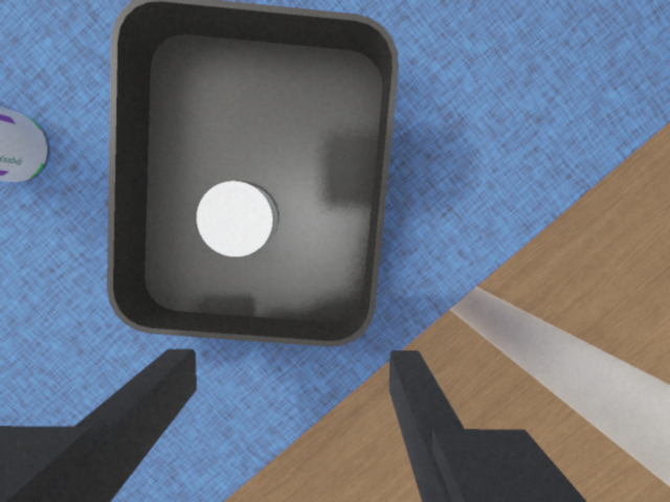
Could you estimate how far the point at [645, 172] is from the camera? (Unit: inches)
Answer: 44.3 in
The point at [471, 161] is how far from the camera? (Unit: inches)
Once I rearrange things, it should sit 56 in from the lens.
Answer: 11.6 in
